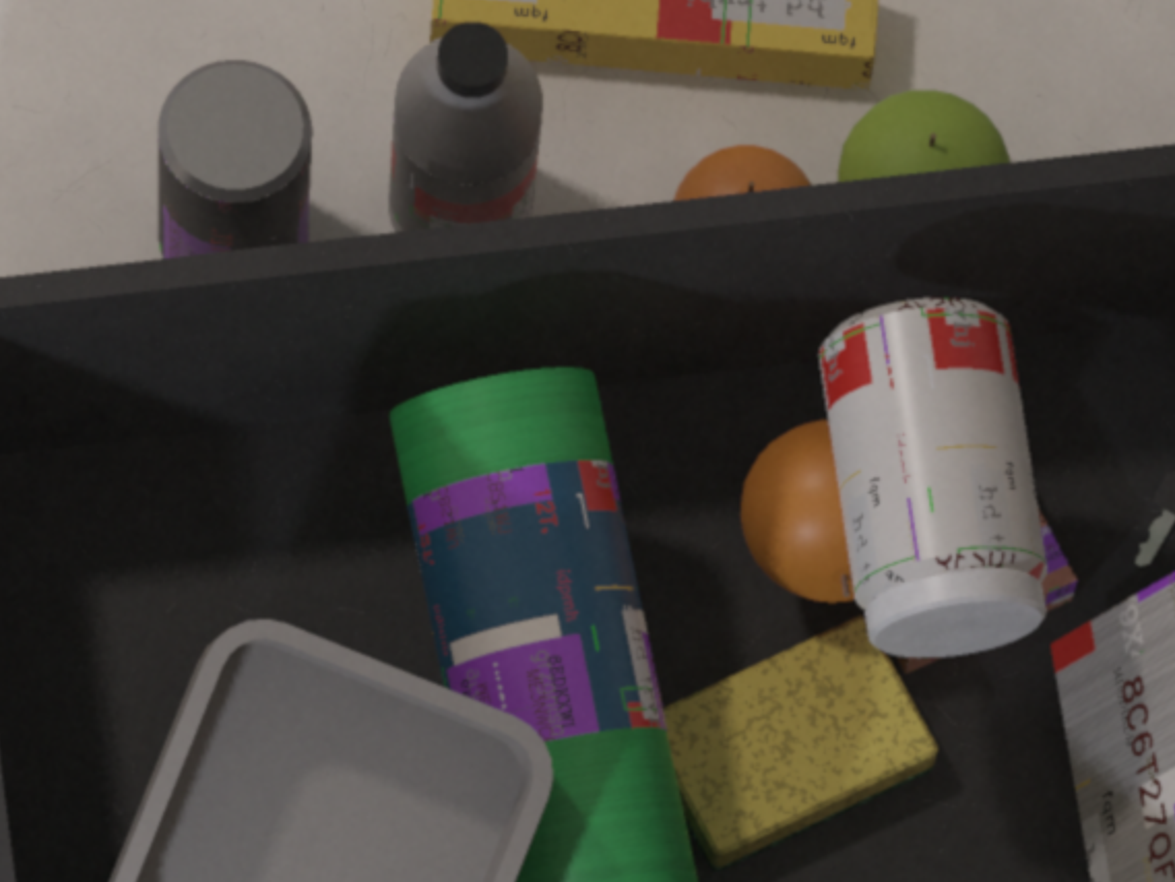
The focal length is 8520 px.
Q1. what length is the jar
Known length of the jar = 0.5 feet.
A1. 0.5 feet

